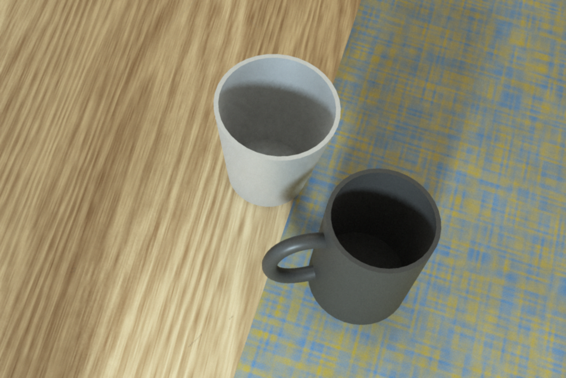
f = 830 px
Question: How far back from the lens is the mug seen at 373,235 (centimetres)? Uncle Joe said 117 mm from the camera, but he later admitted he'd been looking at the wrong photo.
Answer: 58.6

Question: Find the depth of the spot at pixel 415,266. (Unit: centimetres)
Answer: 48.3

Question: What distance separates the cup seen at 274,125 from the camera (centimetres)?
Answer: 60.3

